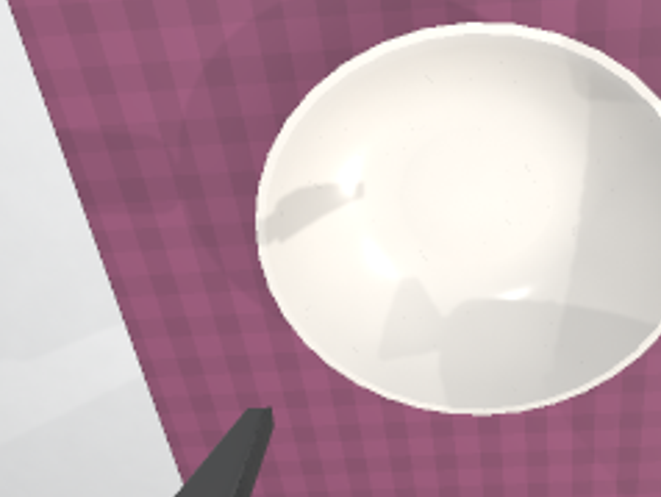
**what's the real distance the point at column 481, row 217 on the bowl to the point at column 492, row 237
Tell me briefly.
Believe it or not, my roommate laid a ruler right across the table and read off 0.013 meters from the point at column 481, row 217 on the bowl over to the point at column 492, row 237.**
It's 0.013 meters, as stated.

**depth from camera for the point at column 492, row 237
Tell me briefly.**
The camera is 0.325 meters from the point at column 492, row 237.

